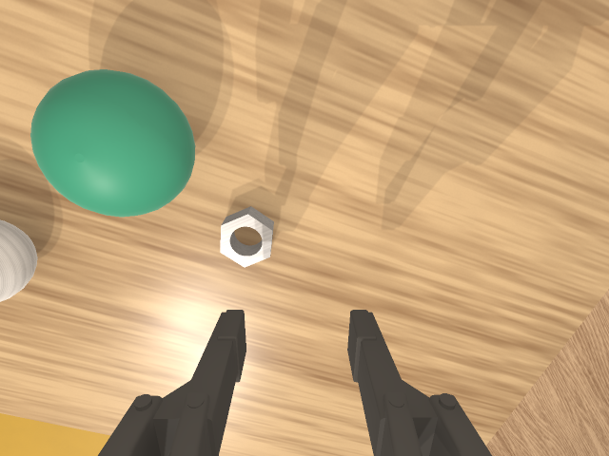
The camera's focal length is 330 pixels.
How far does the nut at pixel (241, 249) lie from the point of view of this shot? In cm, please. 17.5
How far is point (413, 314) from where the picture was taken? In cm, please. 20.2
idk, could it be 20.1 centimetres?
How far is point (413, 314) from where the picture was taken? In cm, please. 20.2
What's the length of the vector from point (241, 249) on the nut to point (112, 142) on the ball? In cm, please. 8.3
